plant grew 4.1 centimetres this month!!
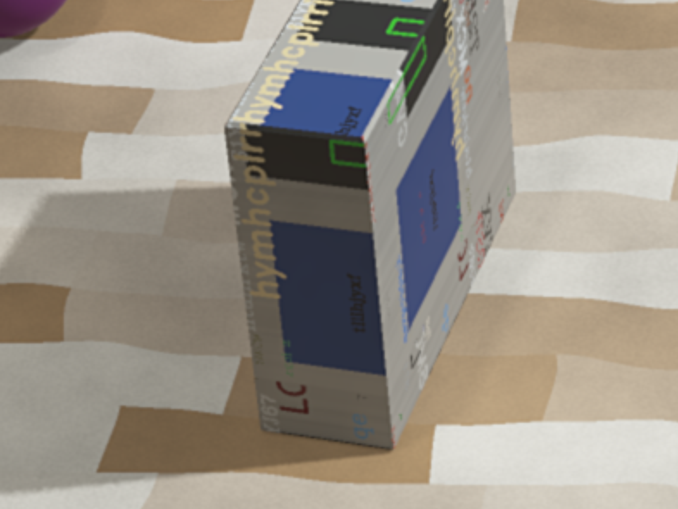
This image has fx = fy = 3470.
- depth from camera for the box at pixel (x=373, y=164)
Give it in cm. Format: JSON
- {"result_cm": 65.1}
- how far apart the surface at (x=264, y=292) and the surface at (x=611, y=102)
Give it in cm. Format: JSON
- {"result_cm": 13.7}
